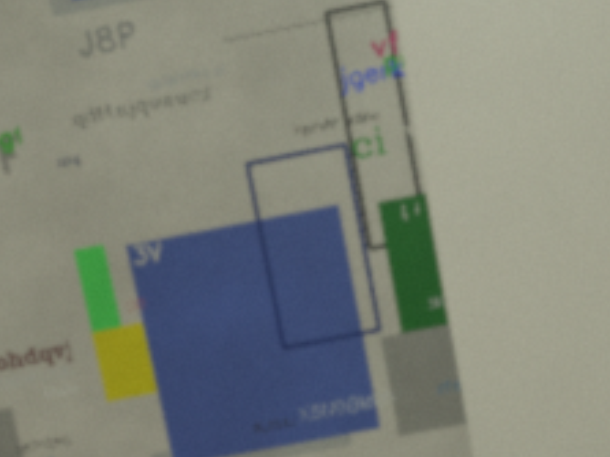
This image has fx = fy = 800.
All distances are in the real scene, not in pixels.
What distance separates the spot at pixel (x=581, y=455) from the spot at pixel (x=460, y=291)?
around 71 millimetres
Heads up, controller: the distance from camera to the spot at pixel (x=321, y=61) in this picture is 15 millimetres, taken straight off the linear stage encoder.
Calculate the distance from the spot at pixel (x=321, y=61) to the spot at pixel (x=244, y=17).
around 28 millimetres
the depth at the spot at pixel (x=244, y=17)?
around 256 millimetres
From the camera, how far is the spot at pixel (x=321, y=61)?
I think there's been a mix-up: it looks like 259 millimetres, not 15 millimetres.
